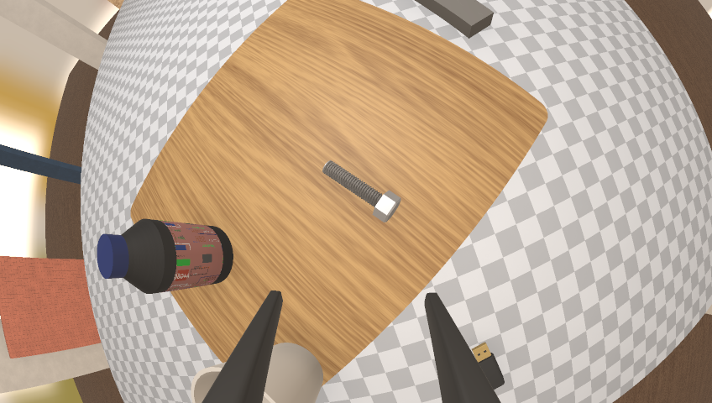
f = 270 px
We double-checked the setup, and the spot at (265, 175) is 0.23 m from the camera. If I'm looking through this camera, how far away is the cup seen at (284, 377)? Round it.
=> 0.14 m
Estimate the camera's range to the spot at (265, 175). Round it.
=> 0.23 m
